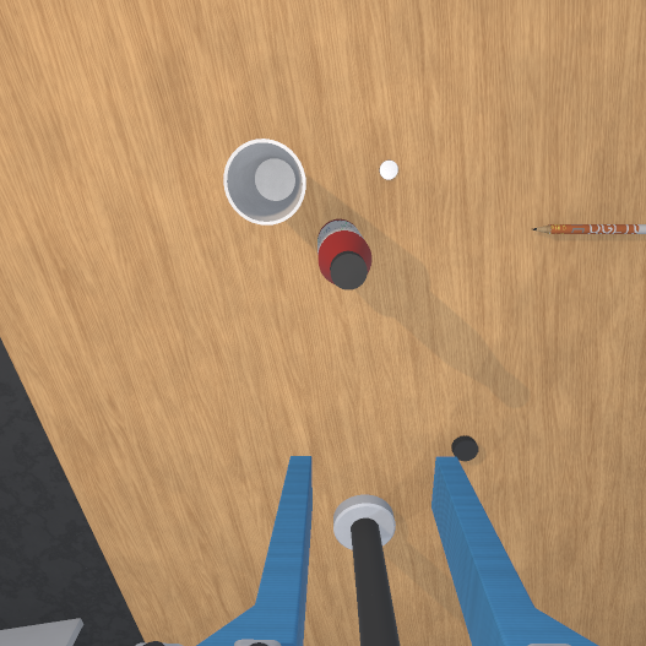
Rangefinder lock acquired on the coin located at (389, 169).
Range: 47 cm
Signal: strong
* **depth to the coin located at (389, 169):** 47 cm.
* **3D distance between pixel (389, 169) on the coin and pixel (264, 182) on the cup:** 13.6 cm.
